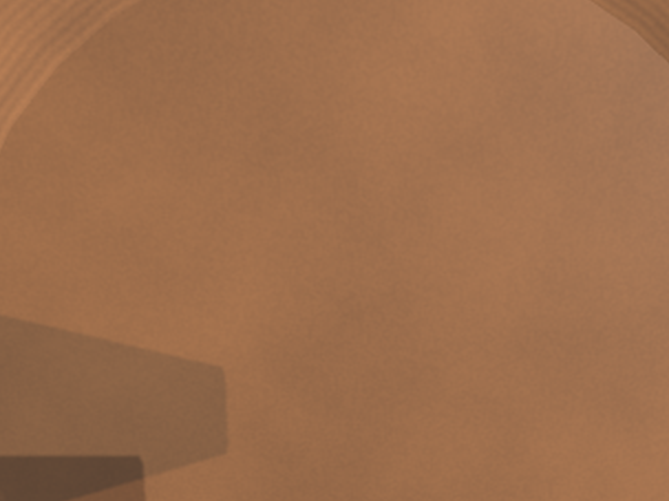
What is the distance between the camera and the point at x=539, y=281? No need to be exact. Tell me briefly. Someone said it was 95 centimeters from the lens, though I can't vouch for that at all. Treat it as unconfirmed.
About 17 centimeters.
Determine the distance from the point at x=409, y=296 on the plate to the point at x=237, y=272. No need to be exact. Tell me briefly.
approx 3 centimeters
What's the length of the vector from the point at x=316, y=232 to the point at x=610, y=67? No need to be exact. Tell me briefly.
Straight line: 5 centimeters.
